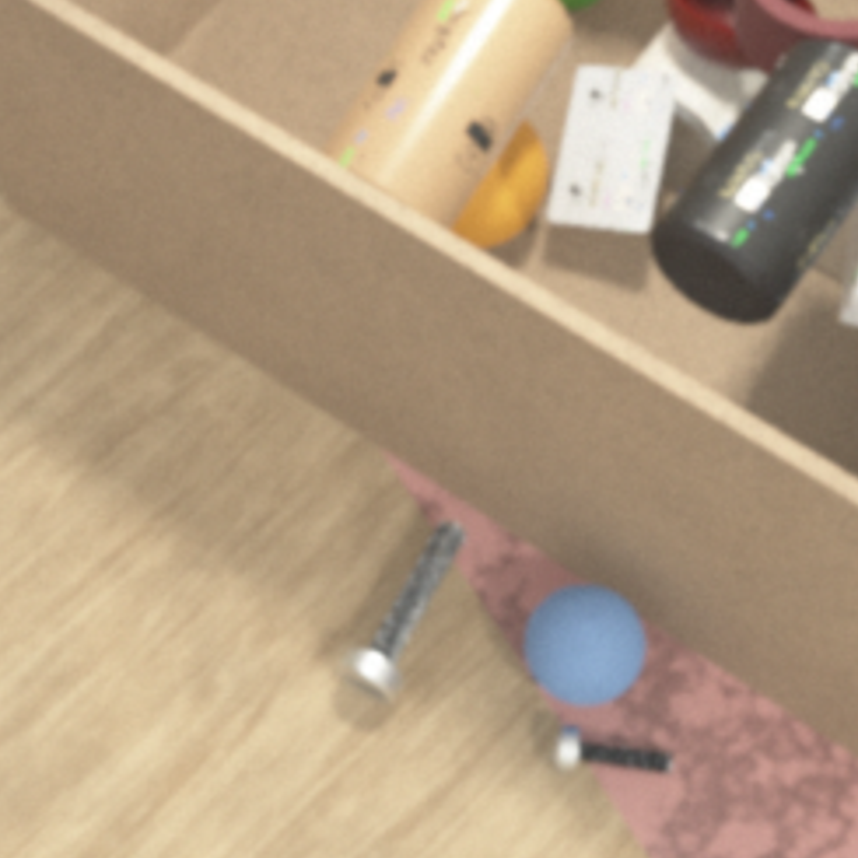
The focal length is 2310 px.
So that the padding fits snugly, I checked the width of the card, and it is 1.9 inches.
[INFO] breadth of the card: 1.9 inches
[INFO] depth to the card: 45.6 inches
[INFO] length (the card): 3.2 inches
